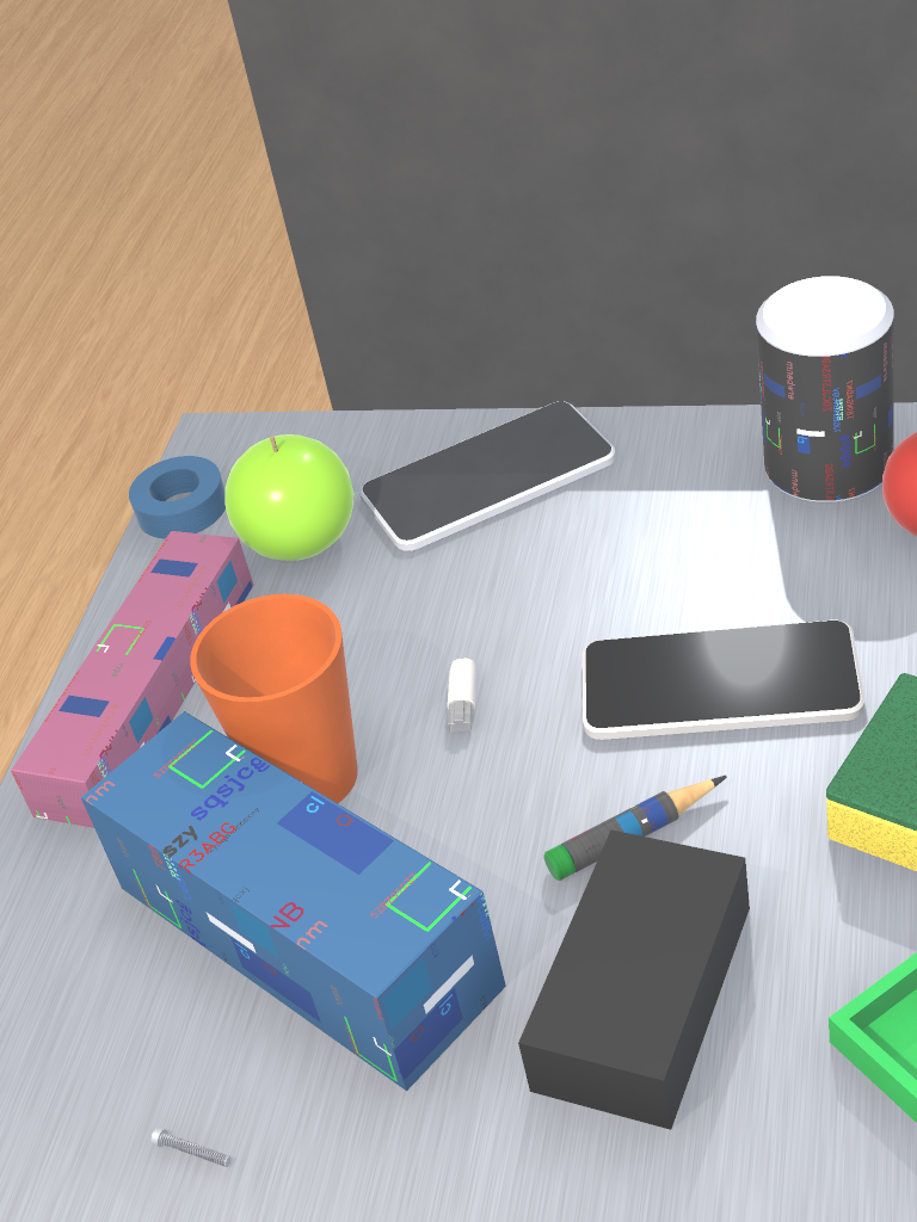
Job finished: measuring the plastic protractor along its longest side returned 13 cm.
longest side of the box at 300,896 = 21 cm
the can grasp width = 7 cm
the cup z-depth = 92 cm
